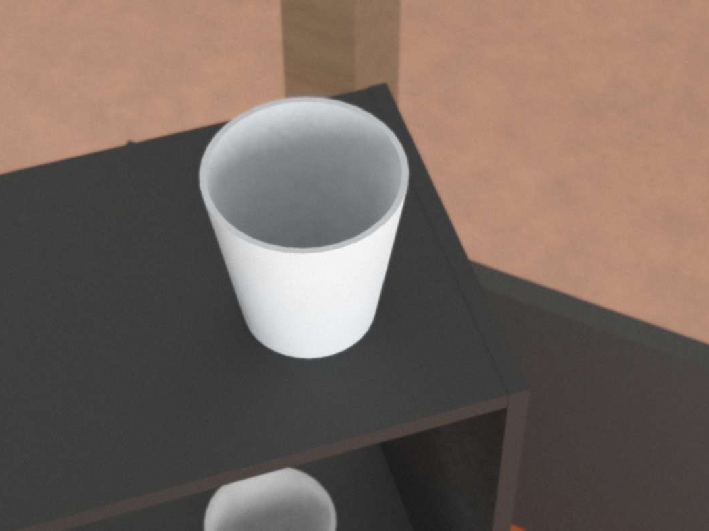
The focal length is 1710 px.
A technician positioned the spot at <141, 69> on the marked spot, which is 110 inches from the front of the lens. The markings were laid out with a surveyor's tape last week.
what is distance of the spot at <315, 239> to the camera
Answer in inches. 32.1 inches
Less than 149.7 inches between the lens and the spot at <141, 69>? Yes
